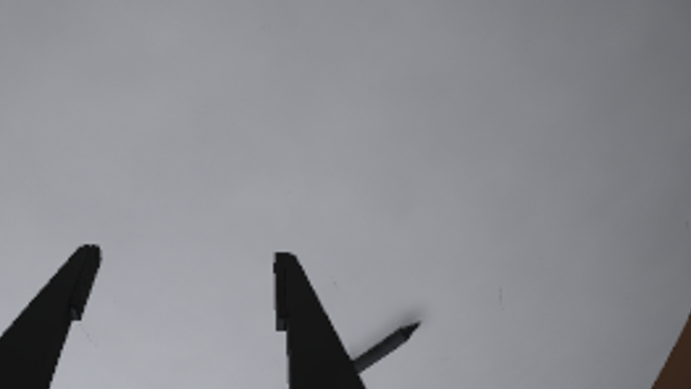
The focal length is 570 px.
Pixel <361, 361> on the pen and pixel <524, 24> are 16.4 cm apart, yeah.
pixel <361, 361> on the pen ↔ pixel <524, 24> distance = 16.4 cm
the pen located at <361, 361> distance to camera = 26.4 cm
